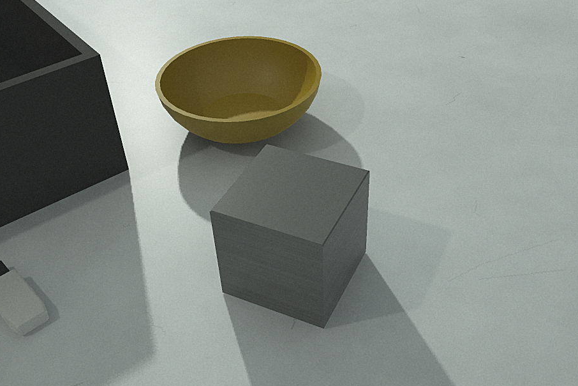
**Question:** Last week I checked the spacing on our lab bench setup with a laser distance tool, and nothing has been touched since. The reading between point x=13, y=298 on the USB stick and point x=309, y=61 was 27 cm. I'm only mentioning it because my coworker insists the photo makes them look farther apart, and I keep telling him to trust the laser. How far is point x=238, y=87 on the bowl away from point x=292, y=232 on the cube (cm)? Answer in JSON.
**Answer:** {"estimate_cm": 24.2}

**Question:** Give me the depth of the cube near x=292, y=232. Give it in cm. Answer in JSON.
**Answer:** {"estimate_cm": 32.4}

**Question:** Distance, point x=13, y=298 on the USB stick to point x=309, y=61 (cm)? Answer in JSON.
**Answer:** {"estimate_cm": 27}

